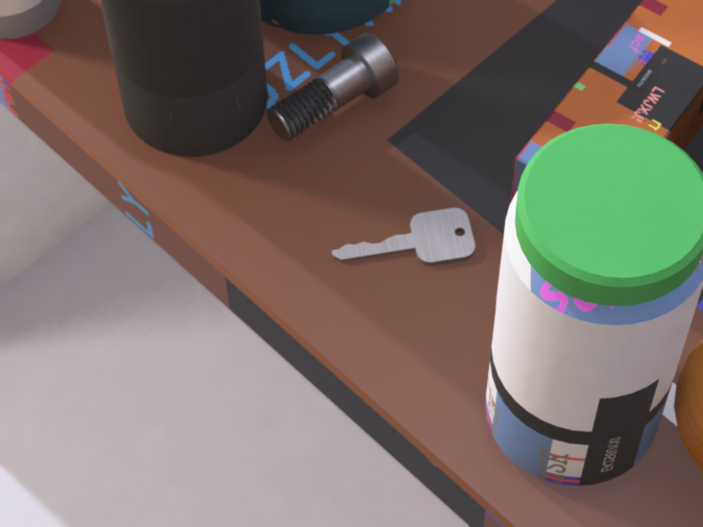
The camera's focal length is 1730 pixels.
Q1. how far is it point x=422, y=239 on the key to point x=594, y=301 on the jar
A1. About 17 centimeters apart.

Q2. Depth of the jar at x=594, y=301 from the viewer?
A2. Maybe 51 centimeters.

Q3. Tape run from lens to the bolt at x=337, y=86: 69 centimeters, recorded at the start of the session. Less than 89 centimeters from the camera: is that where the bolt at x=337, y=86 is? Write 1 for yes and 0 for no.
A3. 1

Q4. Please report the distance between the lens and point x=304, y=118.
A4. 69 centimeters.

